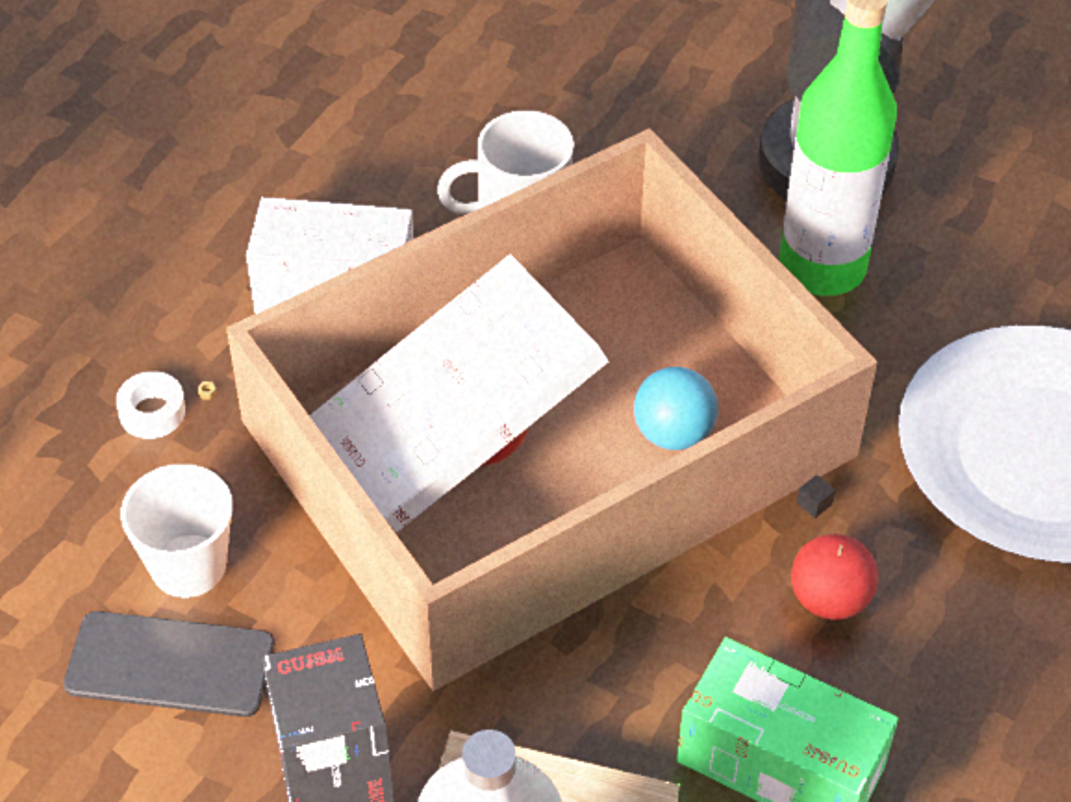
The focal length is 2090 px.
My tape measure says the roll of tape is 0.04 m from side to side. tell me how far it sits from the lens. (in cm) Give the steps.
True size ~ 4.0 cm (your figure)
Endpoints: (119, 413), (182, 397)
Size in the image = sqrt((182 - 119)**2 + (413 - 397)**2) = 65 px
Depth = focal length * true size / size in the image = 2090 * 4.0 / 65 = 128.6 cm
